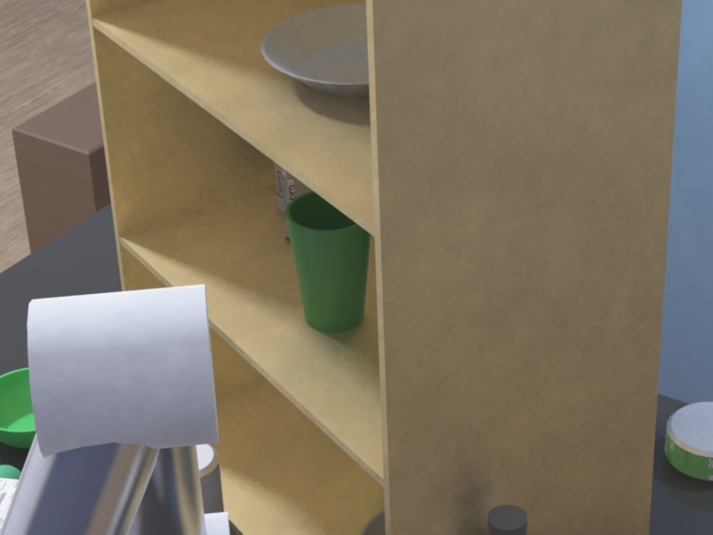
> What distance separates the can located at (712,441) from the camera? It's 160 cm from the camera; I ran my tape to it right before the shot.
160 cm
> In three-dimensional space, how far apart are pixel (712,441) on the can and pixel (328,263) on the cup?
42 cm
